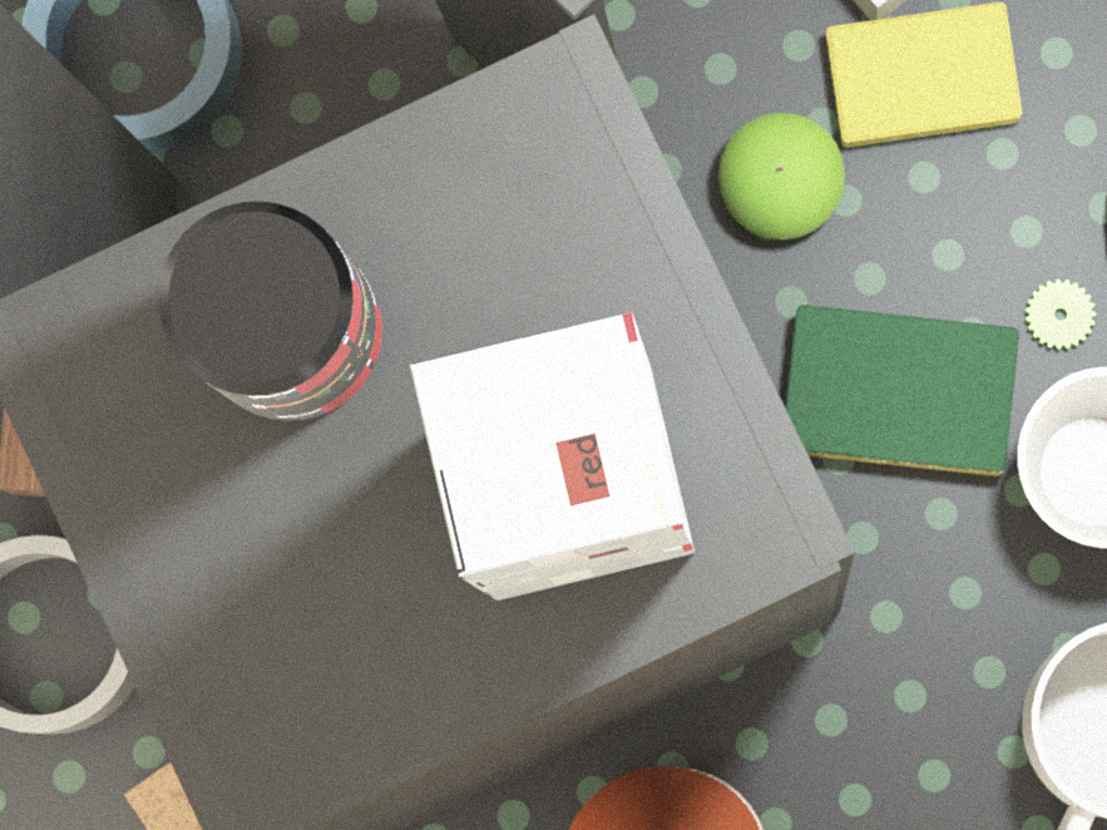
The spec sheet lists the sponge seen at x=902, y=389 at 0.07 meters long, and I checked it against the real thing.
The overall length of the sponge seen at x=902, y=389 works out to 0.07 meters.
